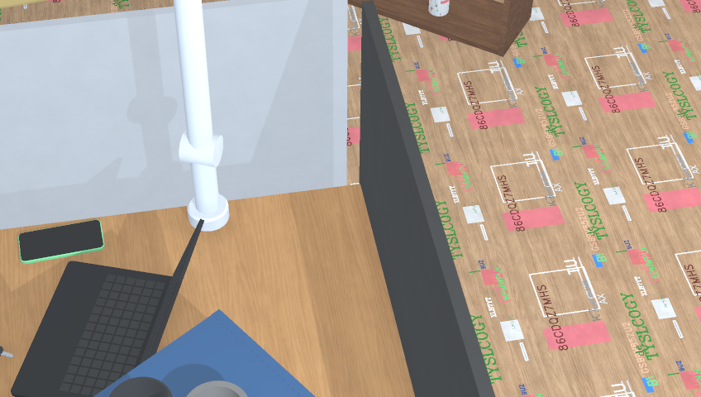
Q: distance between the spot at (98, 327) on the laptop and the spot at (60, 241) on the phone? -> ~0.23 metres
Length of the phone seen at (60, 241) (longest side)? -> ~0.16 metres
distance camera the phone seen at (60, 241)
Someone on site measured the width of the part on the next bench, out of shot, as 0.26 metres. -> ~2.45 metres
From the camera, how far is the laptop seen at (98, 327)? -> ~2.31 metres
